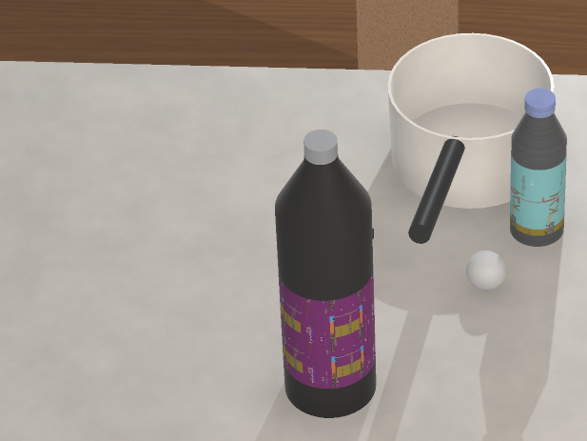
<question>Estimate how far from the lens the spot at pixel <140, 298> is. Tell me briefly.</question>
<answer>About 9.5 feet.</answer>
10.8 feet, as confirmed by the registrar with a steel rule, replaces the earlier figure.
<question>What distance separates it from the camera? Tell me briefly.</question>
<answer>The depth is 10.8 feet.</answer>
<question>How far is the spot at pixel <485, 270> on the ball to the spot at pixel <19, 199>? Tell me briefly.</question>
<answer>Straight line: 1.9 feet.</answer>
